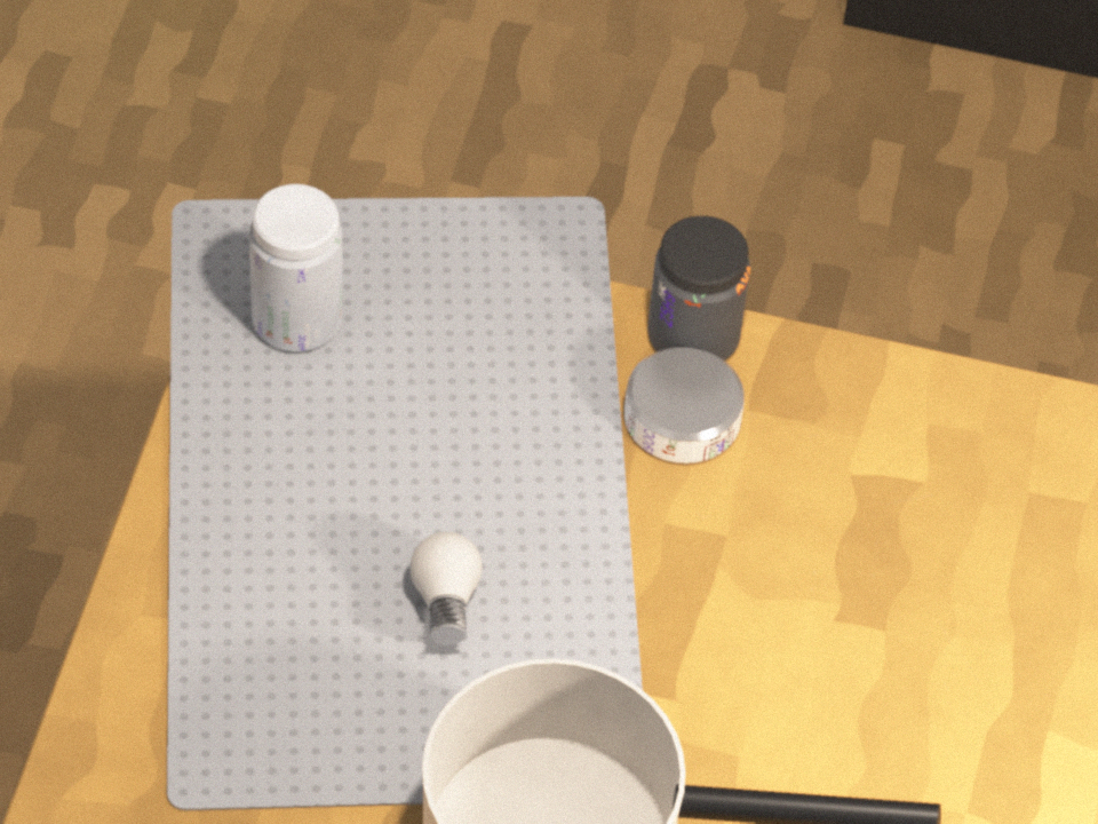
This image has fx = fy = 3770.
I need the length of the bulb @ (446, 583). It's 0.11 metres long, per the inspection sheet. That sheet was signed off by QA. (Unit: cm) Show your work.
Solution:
Actual size ≈ 11.0 cm (your figure)
So the length is 11.0 cm.
